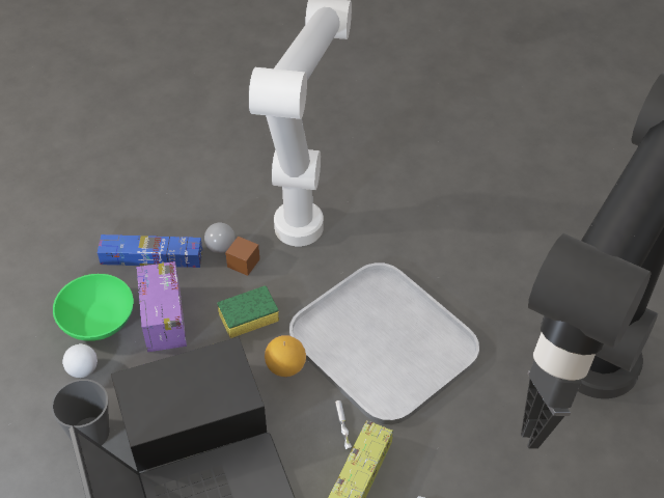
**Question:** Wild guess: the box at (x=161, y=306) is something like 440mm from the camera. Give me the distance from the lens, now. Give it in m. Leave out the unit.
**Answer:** 1.85

